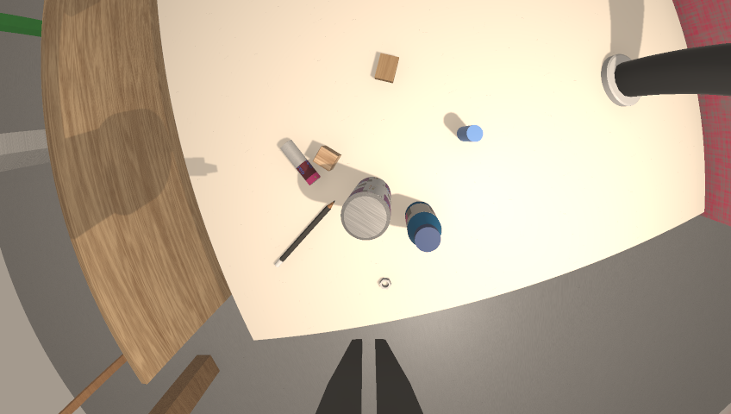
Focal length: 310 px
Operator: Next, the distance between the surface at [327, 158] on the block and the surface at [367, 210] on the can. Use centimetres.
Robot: Around 12.7 cm, point to point.
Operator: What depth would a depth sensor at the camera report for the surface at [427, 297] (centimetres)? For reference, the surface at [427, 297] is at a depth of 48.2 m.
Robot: It looks closer to 48.2 cm, so I'd double-check that 48.2 m.
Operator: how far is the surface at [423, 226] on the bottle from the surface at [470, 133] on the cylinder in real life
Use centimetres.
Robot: Close to 13.2 cm.
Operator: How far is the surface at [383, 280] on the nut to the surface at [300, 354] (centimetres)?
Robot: Straight line: 127.6 cm.
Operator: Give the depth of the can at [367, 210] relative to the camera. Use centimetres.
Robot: Looks like 32 cm.
